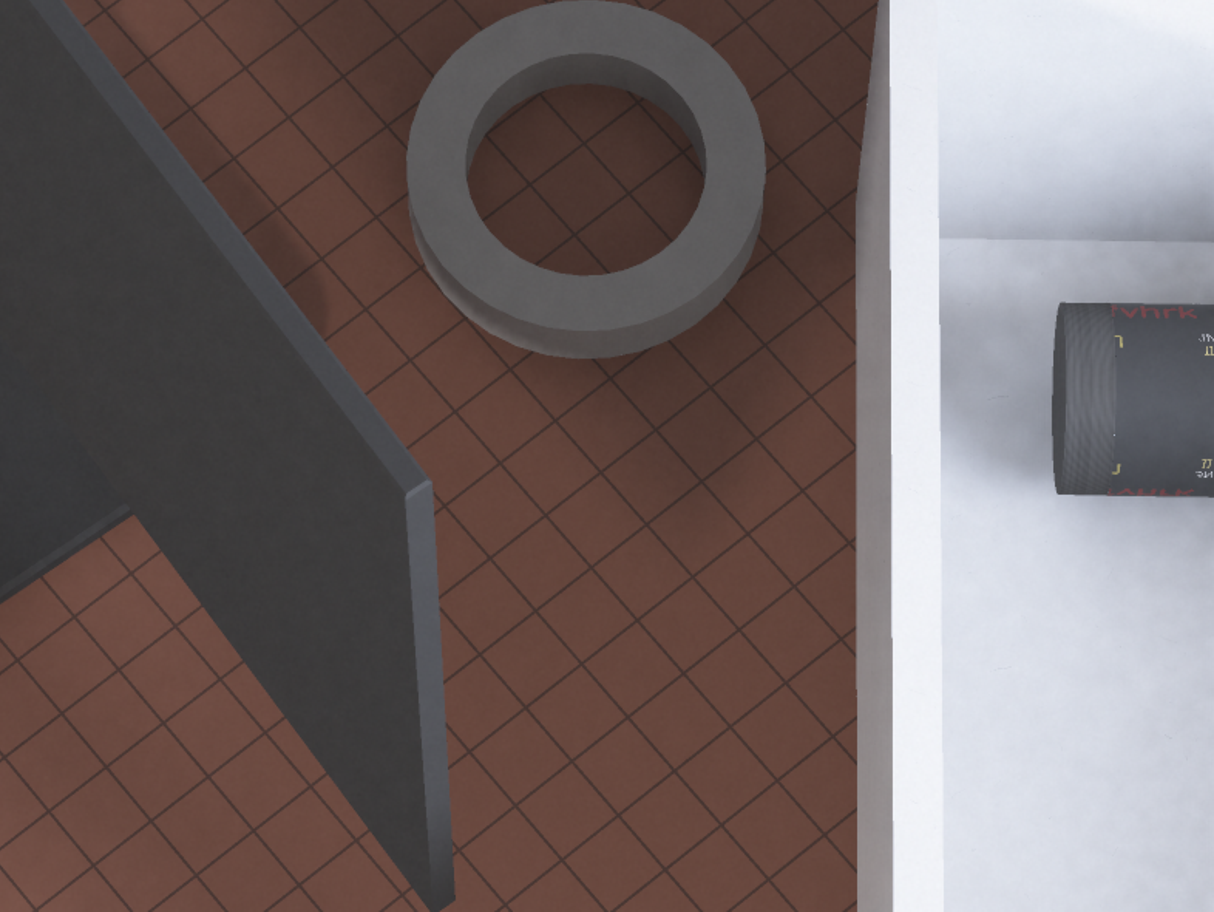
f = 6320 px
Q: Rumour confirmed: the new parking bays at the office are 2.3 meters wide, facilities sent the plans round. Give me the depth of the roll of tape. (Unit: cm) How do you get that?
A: Actual span: about 11.2 cm
Opposite edges: (408, 179), (763, 179)
Span in the image = 763 - 408 = 355 px
Distance from the camera = focal length * actual span / span in the image = 6320 * 11.2 / 355 = 199.4 cm
